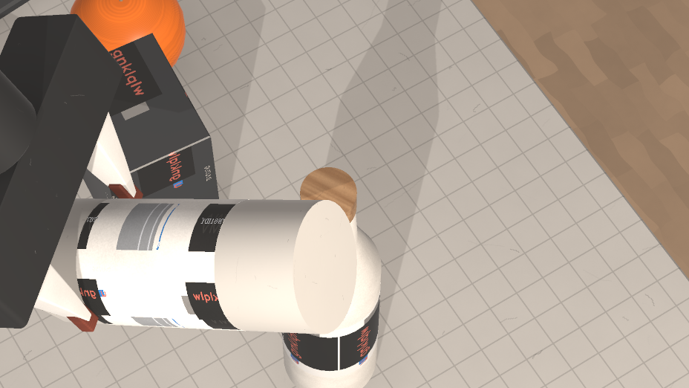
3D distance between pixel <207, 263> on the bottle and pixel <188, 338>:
36.4 centimeters
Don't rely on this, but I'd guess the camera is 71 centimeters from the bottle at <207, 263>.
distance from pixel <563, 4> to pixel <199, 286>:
129 centimeters
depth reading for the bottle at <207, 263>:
77.2 centimeters
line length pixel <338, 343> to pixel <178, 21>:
27.7 centimeters
